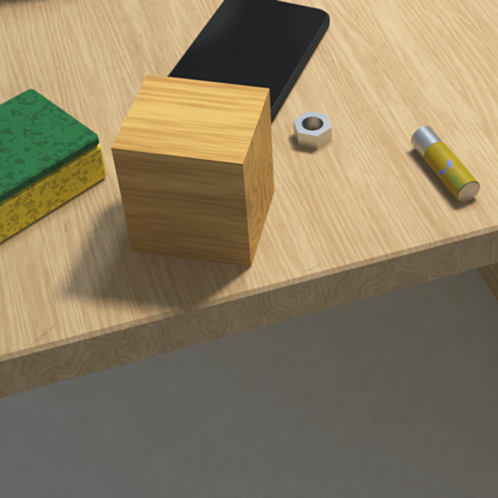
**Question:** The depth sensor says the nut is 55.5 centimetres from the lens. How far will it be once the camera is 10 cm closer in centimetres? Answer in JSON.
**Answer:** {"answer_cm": 45.5}

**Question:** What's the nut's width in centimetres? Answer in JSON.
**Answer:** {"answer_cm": 2}

